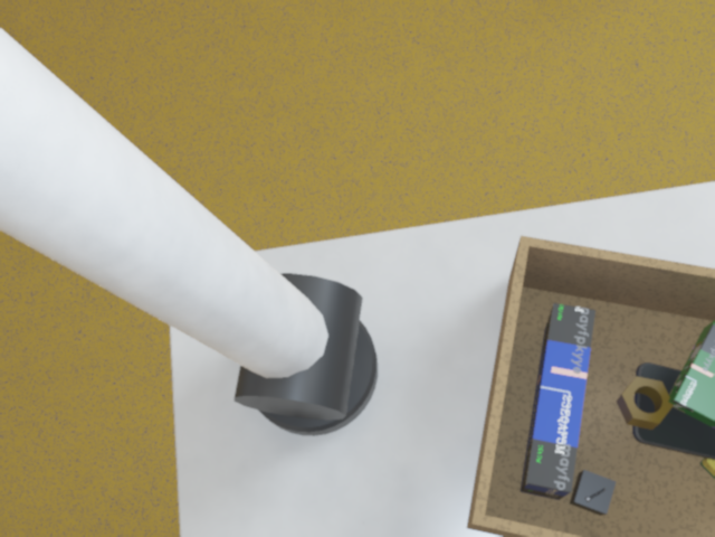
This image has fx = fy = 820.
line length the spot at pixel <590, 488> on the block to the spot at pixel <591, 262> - 8.2 inches
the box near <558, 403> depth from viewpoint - 28.6 inches
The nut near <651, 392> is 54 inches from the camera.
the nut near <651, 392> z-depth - 54 inches
